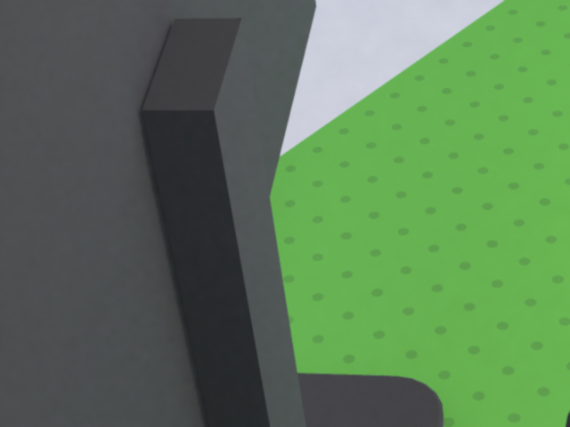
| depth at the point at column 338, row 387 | 0.815 m |
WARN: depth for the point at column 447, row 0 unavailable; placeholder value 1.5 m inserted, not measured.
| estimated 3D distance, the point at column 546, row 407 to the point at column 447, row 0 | 1.944 m |
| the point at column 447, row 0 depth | 2.689 m |
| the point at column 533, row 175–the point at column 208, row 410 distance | 0.352 m |
